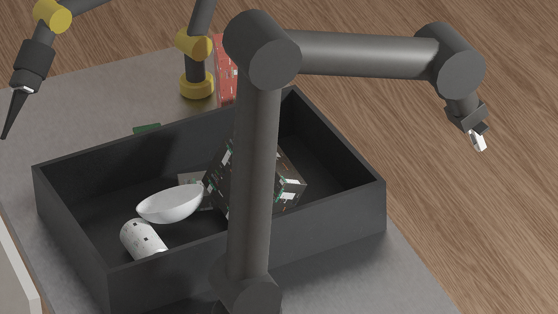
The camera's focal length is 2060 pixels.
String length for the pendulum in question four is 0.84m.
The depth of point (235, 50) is 3.57m.
